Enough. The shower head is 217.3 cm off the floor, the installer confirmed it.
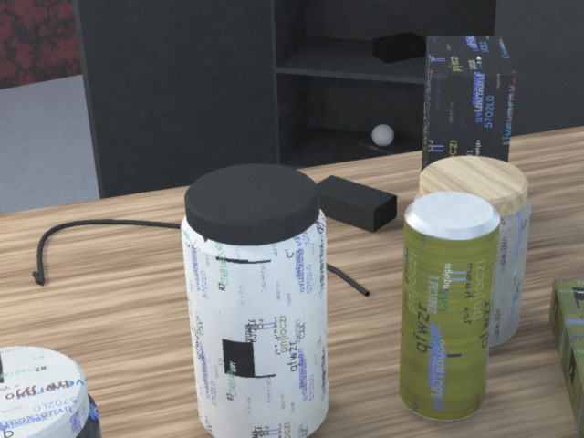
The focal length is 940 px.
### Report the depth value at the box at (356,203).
The camera is separated from the box at (356,203) by 77.8 cm.

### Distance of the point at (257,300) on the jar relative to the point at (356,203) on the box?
The distance from the point at (356,203) on the box to the point at (257,300) on the jar is 29.8 cm.

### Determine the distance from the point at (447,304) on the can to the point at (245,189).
A straight line from the point at (447,304) on the can to the point at (245,189) would be 13 cm long.

